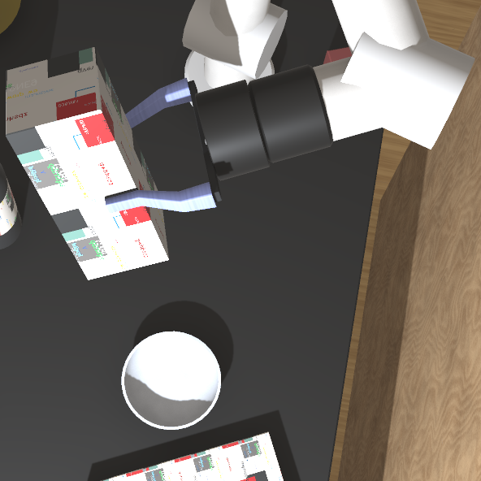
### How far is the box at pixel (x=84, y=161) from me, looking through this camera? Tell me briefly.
818 mm from the camera.

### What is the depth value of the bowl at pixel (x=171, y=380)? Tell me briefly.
Somewhere near 1132 mm.

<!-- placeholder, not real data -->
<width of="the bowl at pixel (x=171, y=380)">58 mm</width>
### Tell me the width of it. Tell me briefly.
Close to 106 mm.

